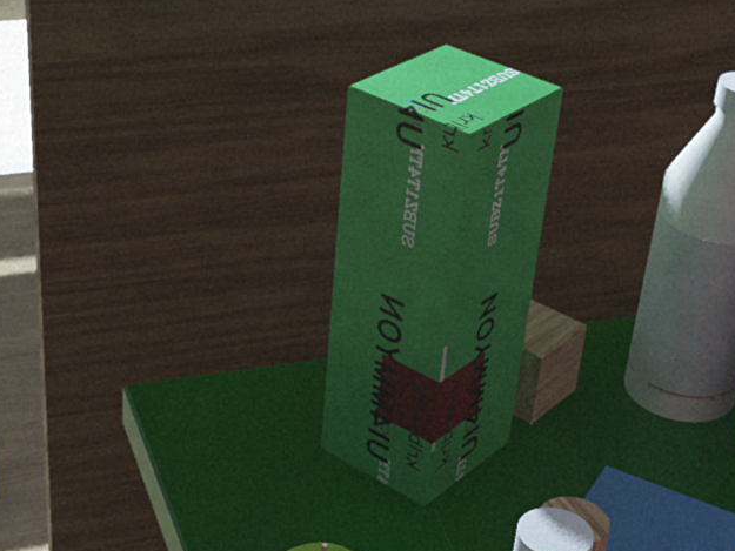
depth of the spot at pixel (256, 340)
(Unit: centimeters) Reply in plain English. Its depth is about 119.1 centimeters.
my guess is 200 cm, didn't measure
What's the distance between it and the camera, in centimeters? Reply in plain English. Close to 119.1 centimeters.
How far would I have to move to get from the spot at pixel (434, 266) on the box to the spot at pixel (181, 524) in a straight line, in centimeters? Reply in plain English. About 18.8 centimeters.
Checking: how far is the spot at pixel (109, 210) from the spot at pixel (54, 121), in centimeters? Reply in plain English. Around 8.3 centimeters, point to point.
